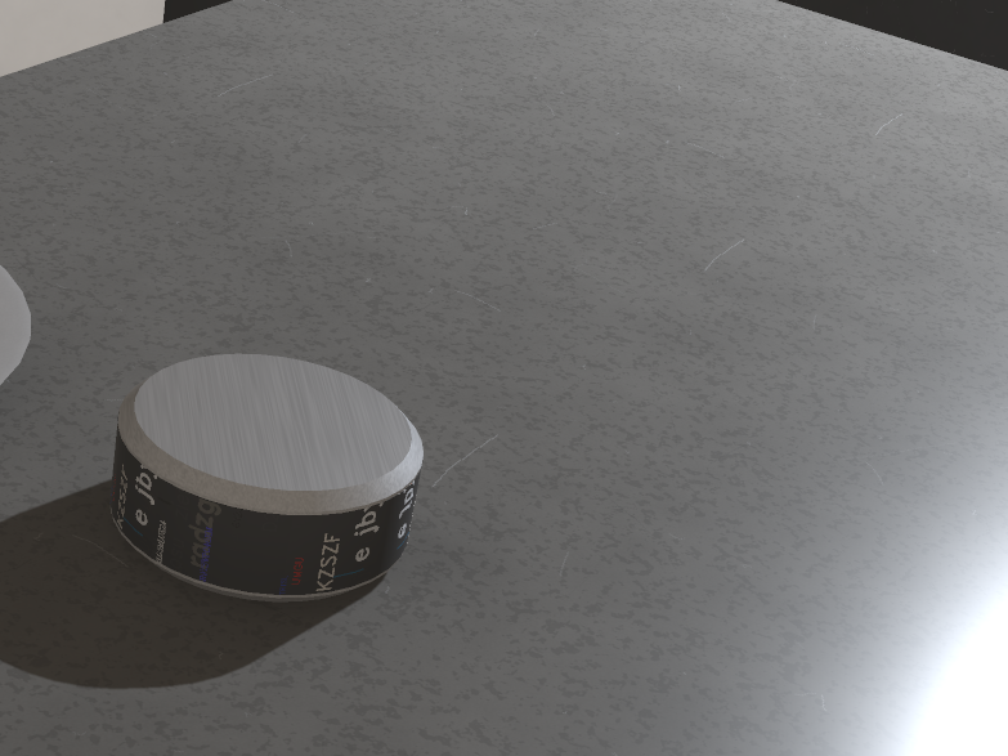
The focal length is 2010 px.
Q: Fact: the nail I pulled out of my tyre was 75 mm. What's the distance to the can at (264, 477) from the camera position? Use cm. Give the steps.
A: Actual size ≈ 8.1 cm
Edges: (115, 459), (415, 497)
Apparent size = √((415 - 115)² + (497 - 459)²) = 302 px
Depth = focal length × actual size / apparent size = 2010 × 8.1 / 302 = 53.9 cm
